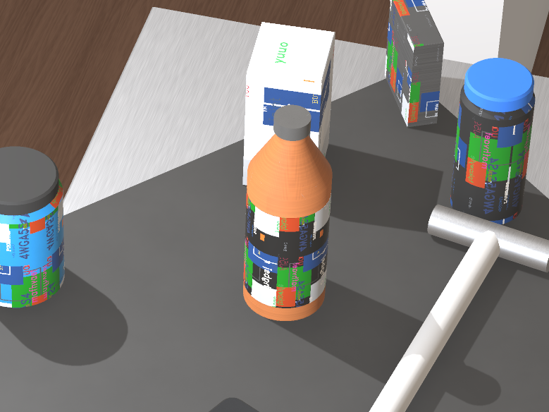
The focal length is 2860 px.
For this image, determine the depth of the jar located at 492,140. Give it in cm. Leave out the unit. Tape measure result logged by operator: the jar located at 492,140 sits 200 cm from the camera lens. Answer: 200
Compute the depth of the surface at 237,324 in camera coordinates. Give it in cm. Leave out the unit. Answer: 198
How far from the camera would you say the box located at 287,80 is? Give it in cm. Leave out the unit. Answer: 201
